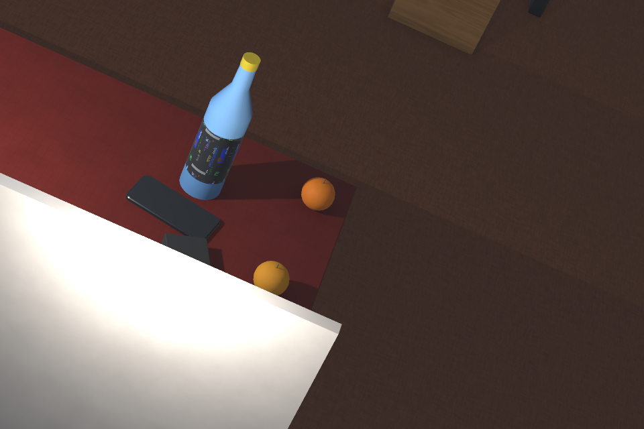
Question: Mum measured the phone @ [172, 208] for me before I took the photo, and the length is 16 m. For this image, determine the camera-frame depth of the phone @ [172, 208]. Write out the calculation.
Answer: 16 m can't be right, so I'll go by the picture.
Real size ~ 15.9 cm
Edges: (134, 185), (211, 232)
Apparent size = sqrt((211 - 134)**2 + (232 - 185)**2) = 90 px
Focal length ~ 1640 px
Distance from the camera = focal length * real size / apparent size = 1640 * 15.9 / 90 = 289.7 cm
